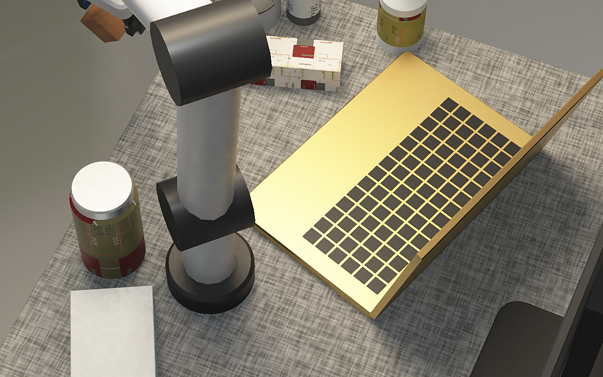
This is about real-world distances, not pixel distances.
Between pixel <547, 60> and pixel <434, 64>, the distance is 1.04 m.
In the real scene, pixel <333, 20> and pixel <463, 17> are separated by 1.05 m, point to point.
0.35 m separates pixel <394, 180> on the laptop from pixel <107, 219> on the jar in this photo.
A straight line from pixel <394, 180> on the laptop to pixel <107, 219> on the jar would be 0.35 m long.
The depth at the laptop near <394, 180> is 1.71 m.
